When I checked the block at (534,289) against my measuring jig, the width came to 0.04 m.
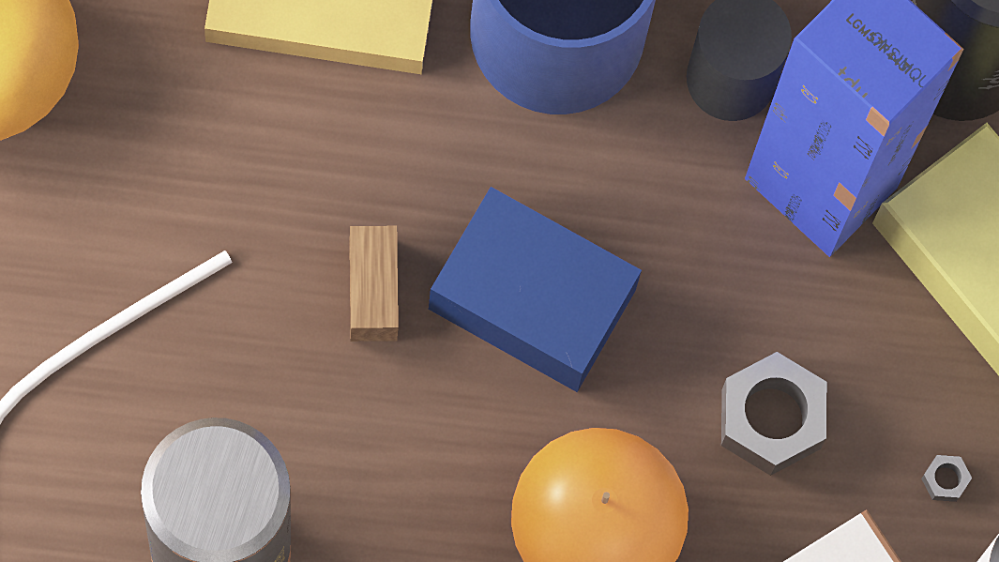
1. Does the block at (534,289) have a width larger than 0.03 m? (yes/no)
Yes
